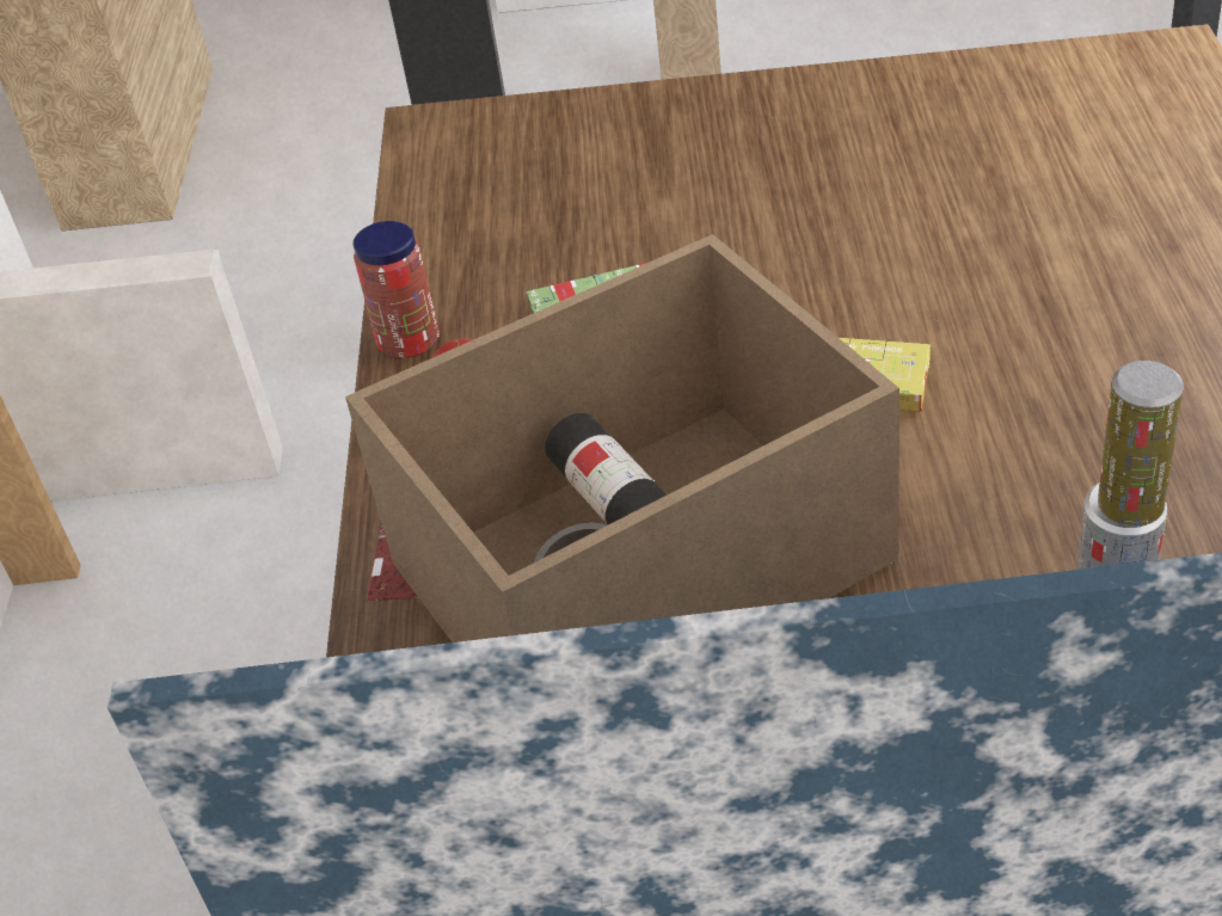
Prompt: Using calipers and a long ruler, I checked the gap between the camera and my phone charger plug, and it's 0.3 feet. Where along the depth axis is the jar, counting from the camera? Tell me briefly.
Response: Looks like 6 feet.

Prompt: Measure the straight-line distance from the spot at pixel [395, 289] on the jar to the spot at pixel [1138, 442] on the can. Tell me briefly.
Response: Around 3 feet, point to point.

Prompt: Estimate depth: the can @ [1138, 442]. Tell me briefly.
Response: Depth: 4.1 feet.

